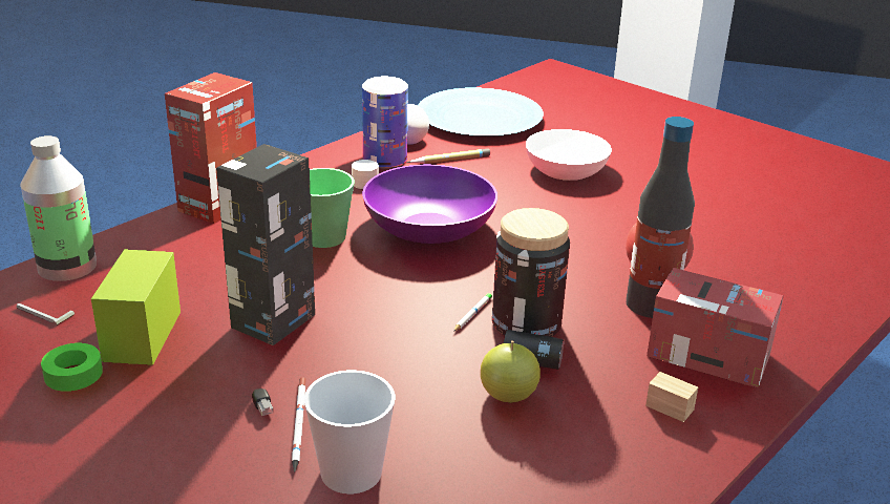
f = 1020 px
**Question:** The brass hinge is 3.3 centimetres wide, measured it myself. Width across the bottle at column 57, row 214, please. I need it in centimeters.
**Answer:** Roughly 6.8 centimetres

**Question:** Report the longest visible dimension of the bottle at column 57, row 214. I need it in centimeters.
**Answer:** Roughly 17.2 centimetres

